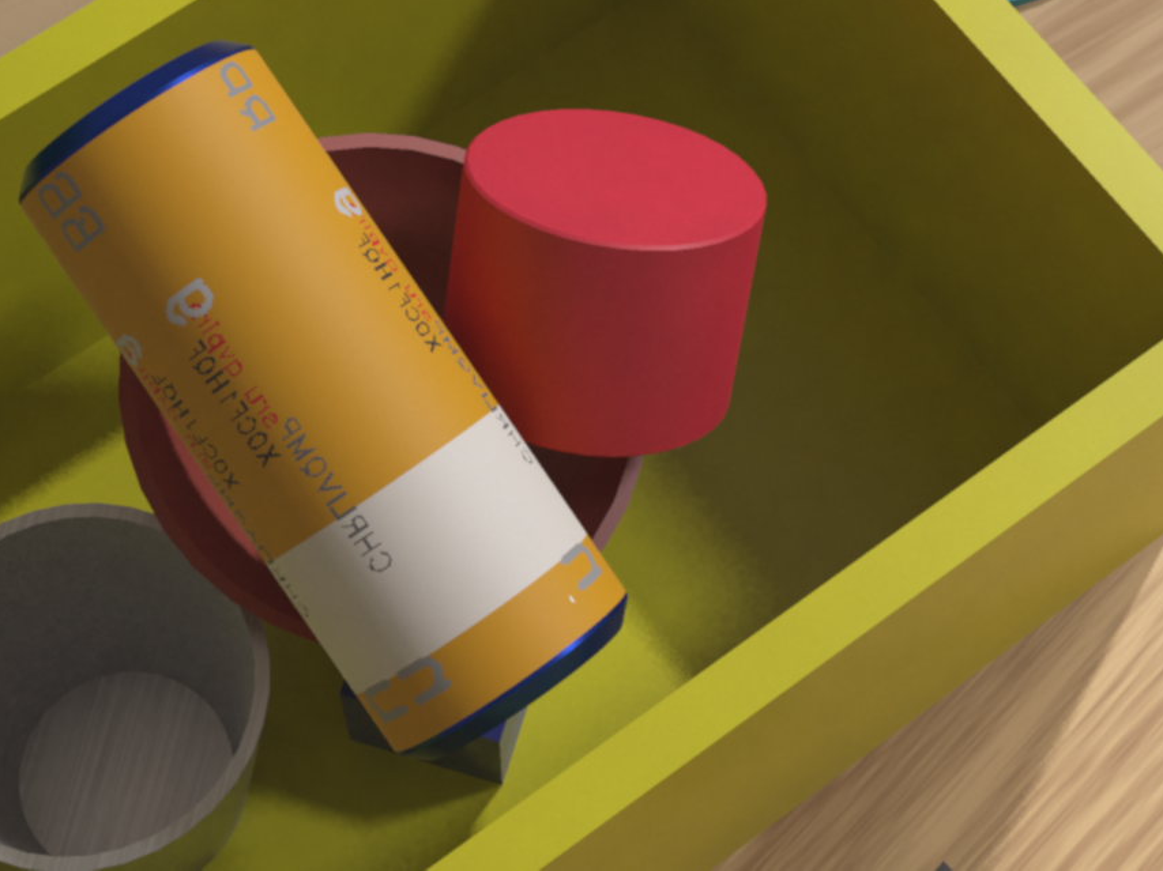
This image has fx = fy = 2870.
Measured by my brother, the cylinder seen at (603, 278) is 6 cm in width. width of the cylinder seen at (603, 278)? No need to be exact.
6 cm.
